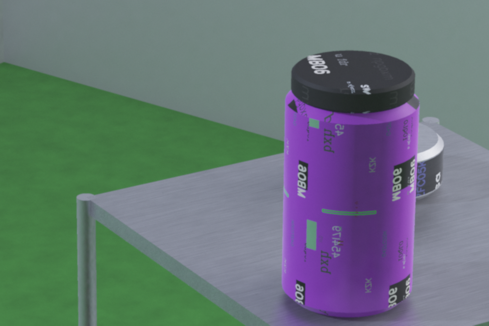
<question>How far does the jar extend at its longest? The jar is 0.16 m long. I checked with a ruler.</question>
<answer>0.16 m</answer>
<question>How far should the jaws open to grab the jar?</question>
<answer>0.08 m</answer>
